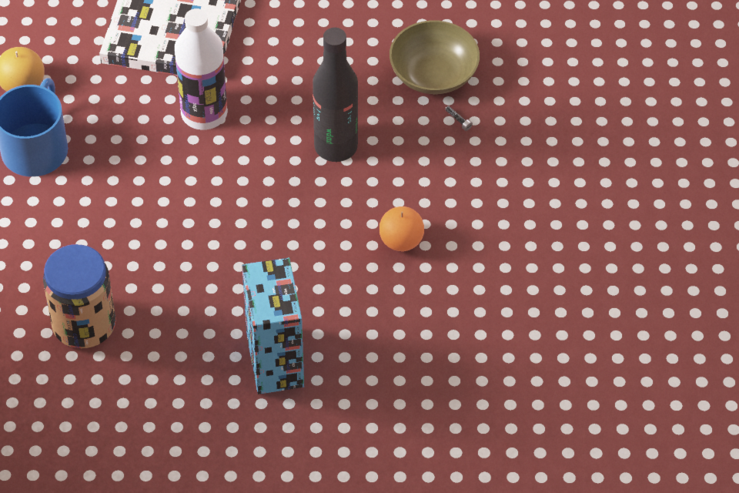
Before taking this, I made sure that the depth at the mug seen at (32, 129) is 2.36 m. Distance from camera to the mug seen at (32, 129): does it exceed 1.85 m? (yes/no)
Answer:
Yes.
